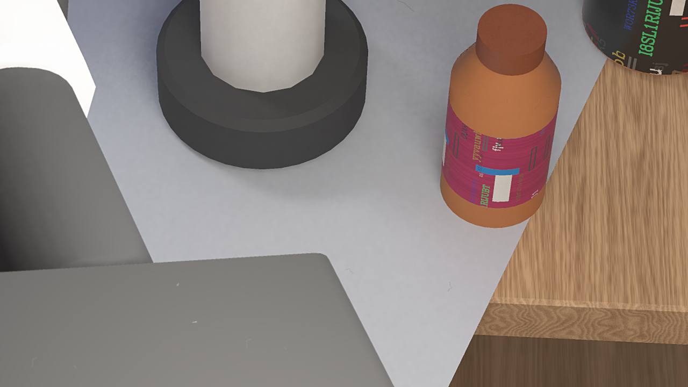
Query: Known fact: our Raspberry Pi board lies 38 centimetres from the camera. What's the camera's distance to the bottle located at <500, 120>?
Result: The z-distance from the camera to the bottle located at <500, 120> is 102.8 centimetres.
